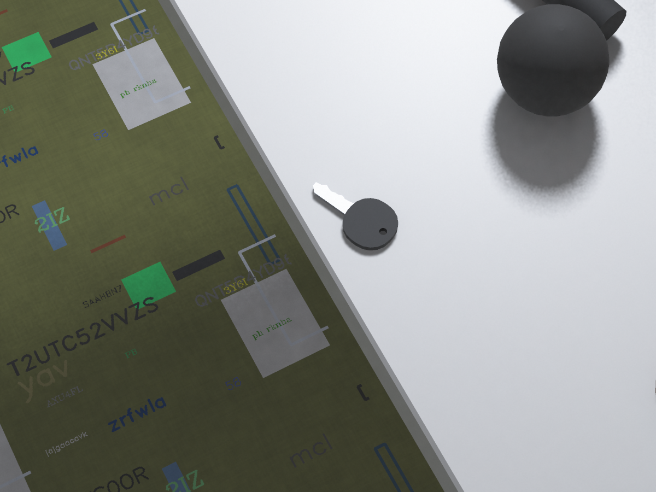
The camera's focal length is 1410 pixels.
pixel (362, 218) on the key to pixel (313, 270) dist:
94.3 centimetres
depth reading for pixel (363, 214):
70.9 centimetres
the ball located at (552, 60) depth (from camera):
69.3 centimetres
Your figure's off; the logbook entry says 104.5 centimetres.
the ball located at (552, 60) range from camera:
104.5 centimetres
